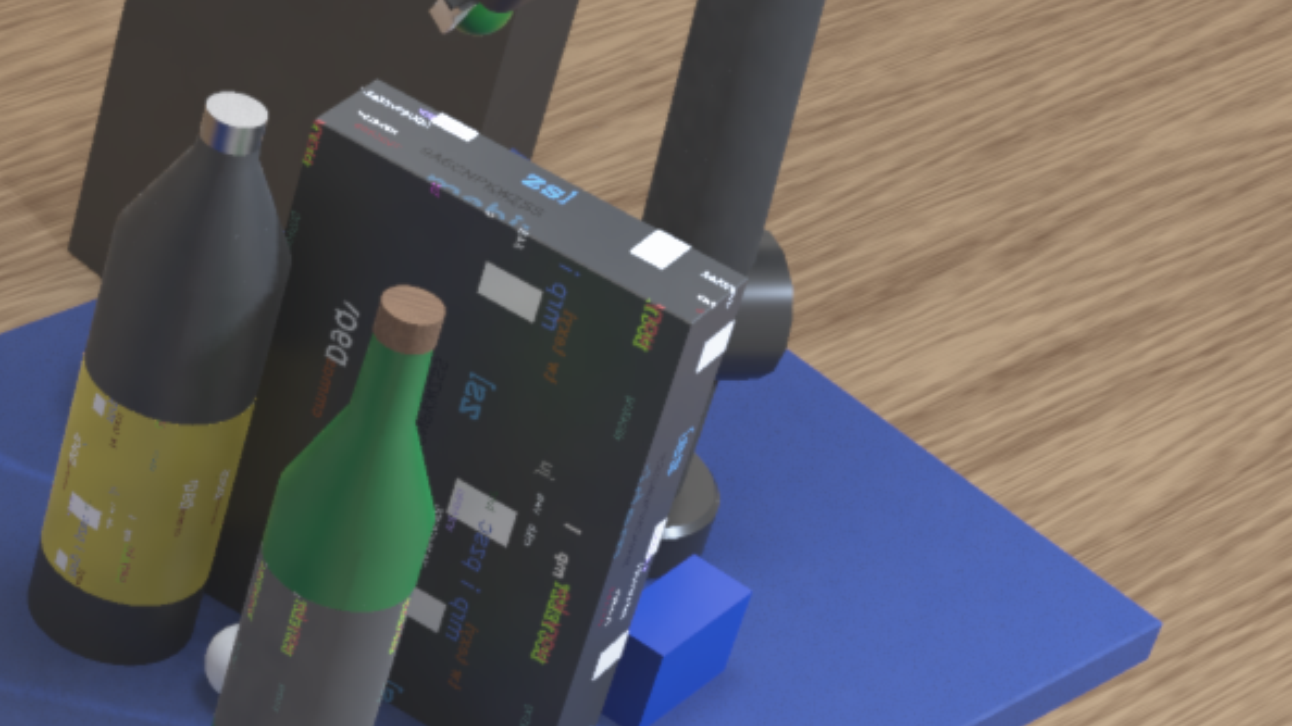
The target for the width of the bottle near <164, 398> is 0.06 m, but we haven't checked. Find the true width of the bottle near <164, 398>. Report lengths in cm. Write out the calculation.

Distance from the camera ≈ 217.9 cm
Opposite edges: (84, 356), (255, 399)
Size in the image = √((255 − 84)² + (399 − 356)²) = 176 px
Focal length ≈ 4450 px
Physical size = distance from the camera × size in the image ÷ focal length = 217.9 × 176 ÷ 4450 = 8.6 cm
